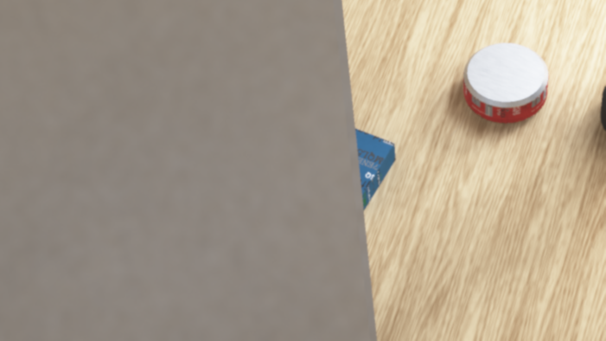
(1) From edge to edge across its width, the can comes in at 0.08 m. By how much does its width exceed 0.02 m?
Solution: 0.06 m
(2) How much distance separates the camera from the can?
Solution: around 1.46 m
